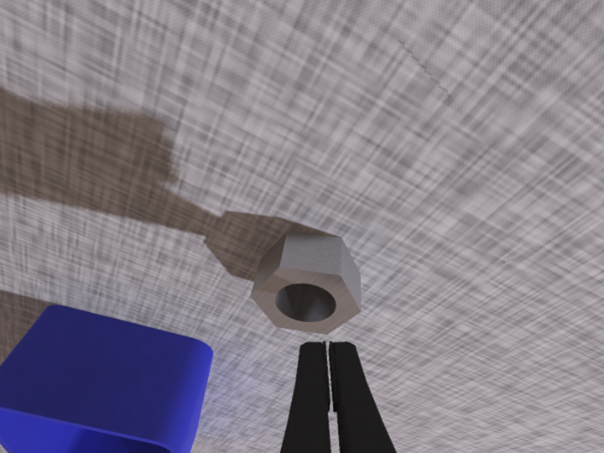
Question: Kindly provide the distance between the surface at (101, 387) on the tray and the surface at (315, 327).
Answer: 9.4 centimeters.

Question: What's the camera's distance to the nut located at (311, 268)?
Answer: 10.9 centimeters.

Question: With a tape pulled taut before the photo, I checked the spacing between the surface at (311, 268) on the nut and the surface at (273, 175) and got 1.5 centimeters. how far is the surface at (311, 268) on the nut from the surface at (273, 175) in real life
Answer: 1.5 centimeters.

